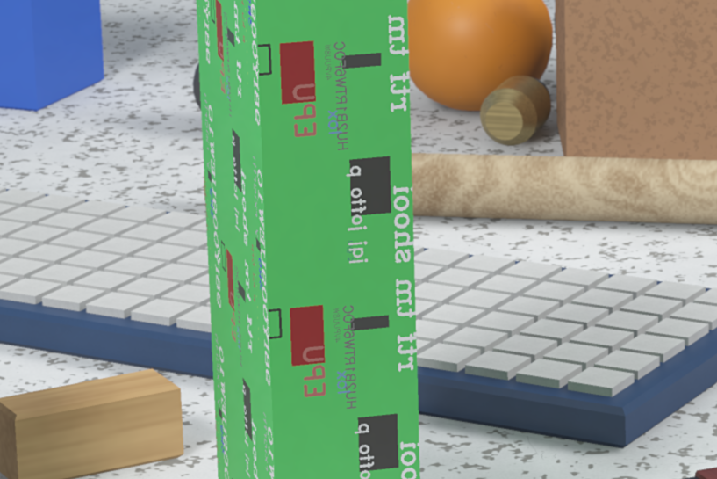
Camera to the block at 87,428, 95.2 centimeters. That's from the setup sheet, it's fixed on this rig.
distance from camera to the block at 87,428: 95.2 centimeters
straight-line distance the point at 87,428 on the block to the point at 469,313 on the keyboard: 14.6 centimeters
